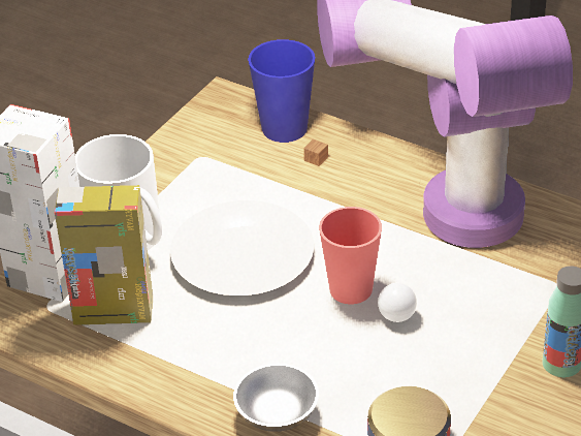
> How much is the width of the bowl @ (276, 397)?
0.09 metres.
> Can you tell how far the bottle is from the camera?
1.59 metres.
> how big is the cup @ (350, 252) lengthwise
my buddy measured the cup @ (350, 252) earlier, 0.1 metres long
0.1 metres.
